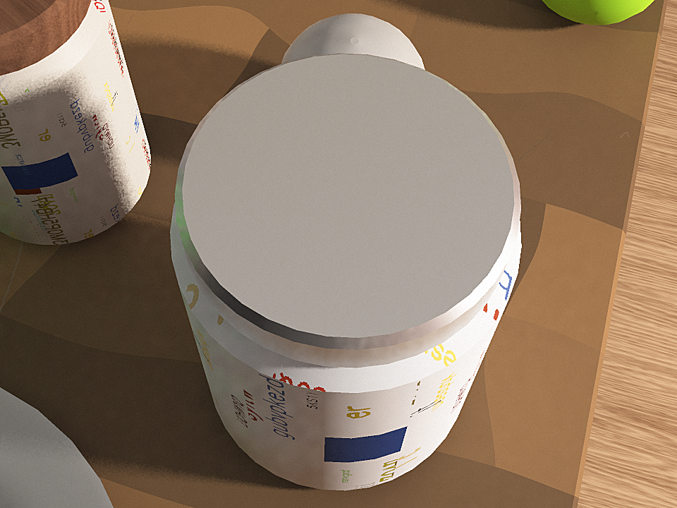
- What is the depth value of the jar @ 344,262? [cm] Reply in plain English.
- The camera is separated from the jar @ 344,262 by 21 cm.
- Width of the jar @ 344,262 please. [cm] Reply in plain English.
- The width across the jar @ 344,262 works out to 8.5 cm.
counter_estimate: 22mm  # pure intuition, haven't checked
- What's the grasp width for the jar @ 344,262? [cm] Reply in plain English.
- Measured across, the jar @ 344,262 comes to 8.5 cm.
